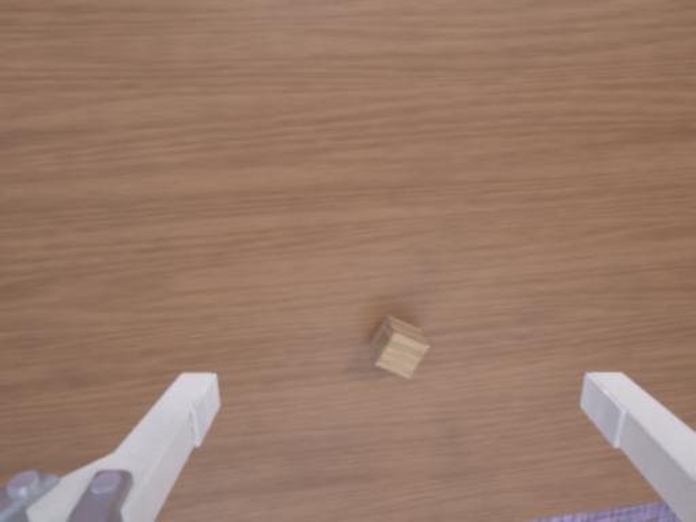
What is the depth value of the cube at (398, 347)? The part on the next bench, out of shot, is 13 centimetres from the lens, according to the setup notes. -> ~26.5 centimetres
